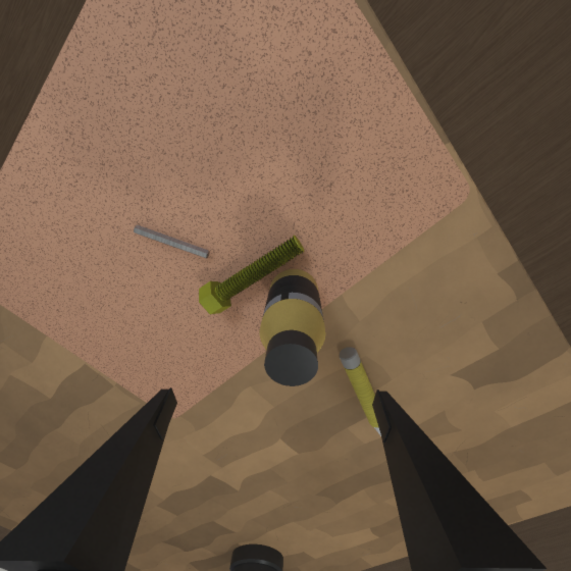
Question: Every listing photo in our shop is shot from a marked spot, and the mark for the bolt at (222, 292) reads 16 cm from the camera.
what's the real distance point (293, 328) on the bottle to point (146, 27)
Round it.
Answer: 16 cm

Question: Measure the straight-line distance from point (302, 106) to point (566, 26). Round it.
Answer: 92 cm

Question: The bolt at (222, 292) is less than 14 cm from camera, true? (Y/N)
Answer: N

